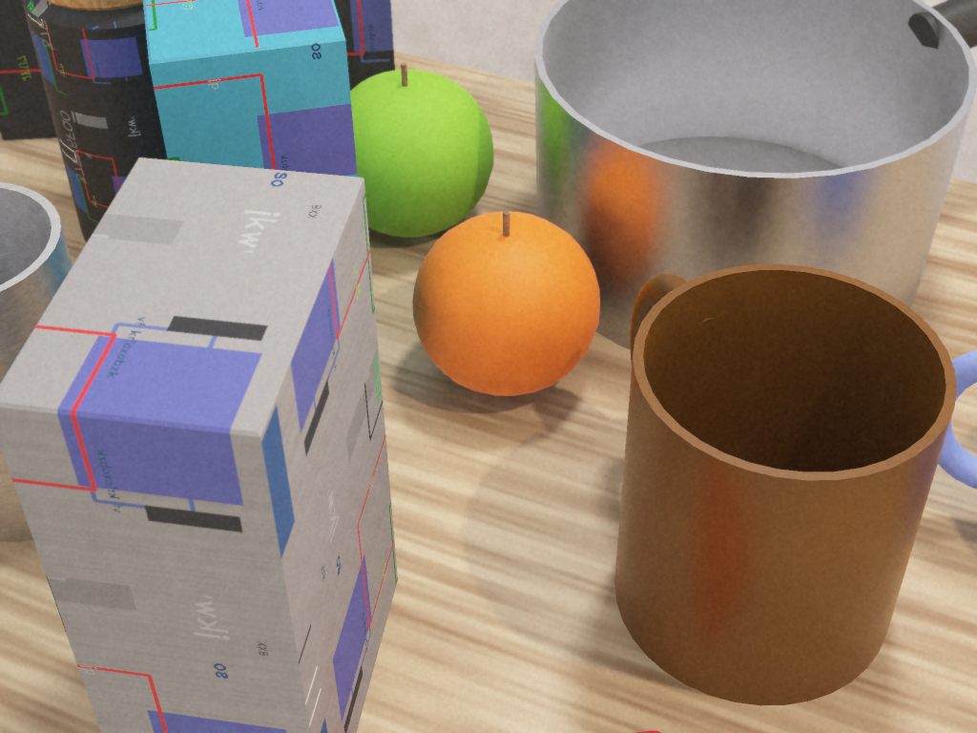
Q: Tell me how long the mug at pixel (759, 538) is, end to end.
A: The true length of the mug at pixel (759, 538), not its pixel size, is 5.4 inches.
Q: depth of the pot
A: The depth of the pot is 26 inches.
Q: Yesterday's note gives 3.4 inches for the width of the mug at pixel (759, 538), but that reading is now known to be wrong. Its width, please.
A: In reality, the mug at pixel (759, 538) is 3.5 inches wide.
